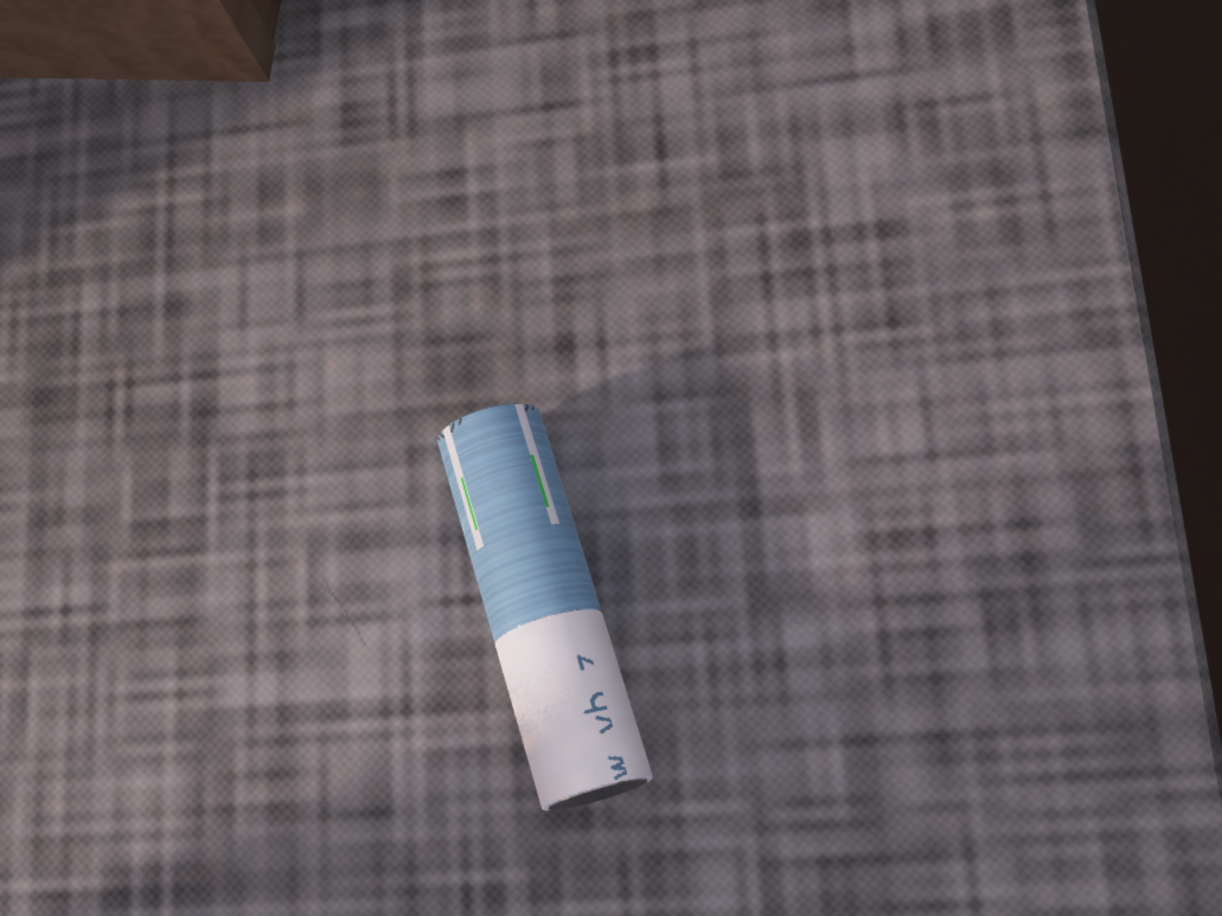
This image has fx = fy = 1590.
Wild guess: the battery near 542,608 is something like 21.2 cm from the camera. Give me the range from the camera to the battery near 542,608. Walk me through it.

Actual size: about 6.6 cm
Endpoints: (479, 410), (599, 799)
Apparent size = sqrt((599 - 479)^2 + (799 - 410)^2) = 407 px
Distance = focal length * actual size / apparent size = 1590 * 6.6 / 407 = 25.8 cm
